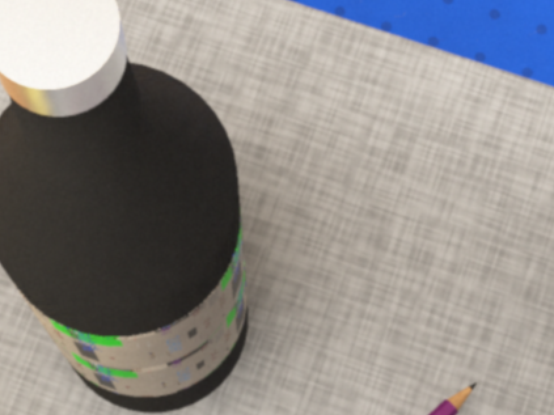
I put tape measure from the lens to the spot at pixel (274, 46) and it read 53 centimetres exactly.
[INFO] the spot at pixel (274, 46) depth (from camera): 53 centimetres
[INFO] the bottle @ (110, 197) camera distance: 31.9 centimetres
